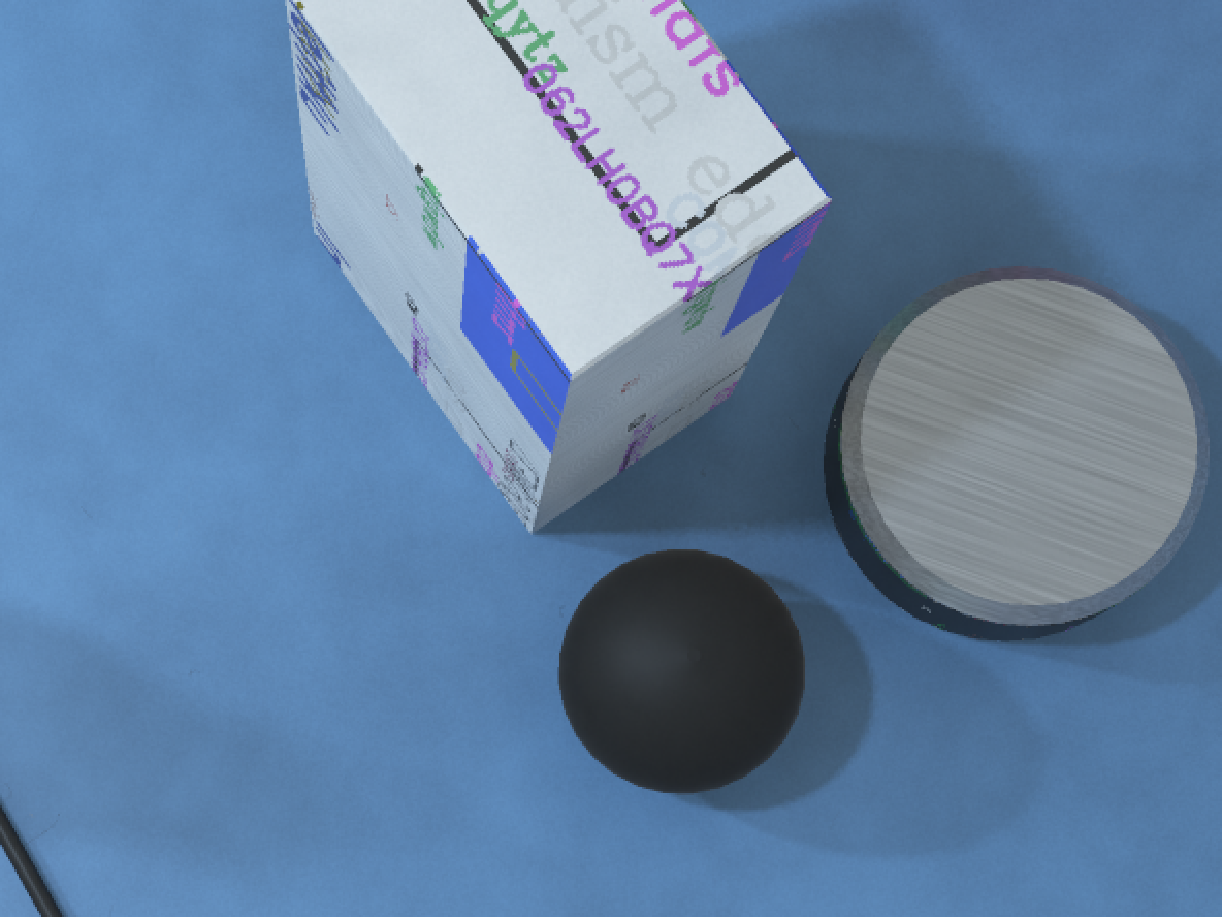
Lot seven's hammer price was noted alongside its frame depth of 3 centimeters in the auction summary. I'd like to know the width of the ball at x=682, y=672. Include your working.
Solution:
Distance ≈ 61.6 cm
Edges: (560, 671), (804, 671)
Apparent span = 804 - 560 = 244 px
Focal length ≈ 2710 px
True span = distance · apparent span / focal length = 61.6 · 244 / 2710 = 5.5 cm
